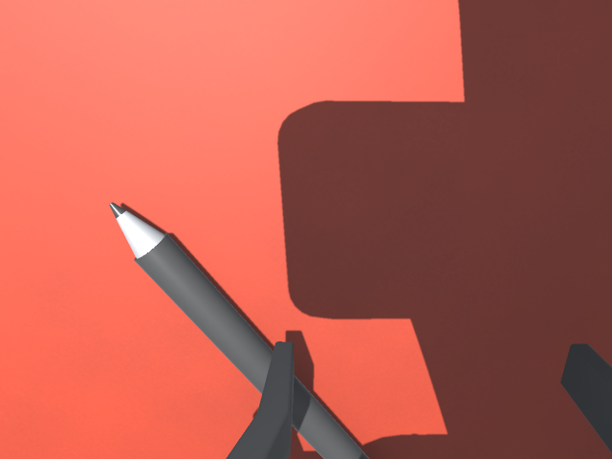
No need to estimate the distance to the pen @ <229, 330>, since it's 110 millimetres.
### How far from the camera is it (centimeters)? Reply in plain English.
I'll go with the given 11cm.

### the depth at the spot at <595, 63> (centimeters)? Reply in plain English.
9.9cm from the camera.

